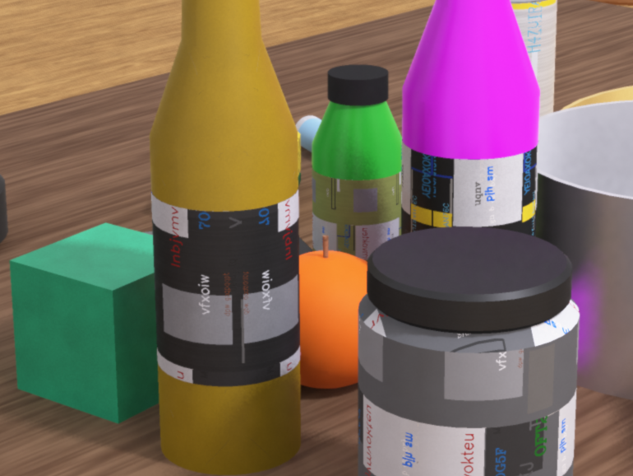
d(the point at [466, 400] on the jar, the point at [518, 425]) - 0.9 inches
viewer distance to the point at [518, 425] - 26.4 inches
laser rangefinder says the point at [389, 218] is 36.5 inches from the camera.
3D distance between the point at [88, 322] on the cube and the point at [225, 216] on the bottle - 4.4 inches
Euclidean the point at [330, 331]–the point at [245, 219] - 4 inches
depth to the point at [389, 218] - 36.5 inches
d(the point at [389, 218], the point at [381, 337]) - 10.1 inches
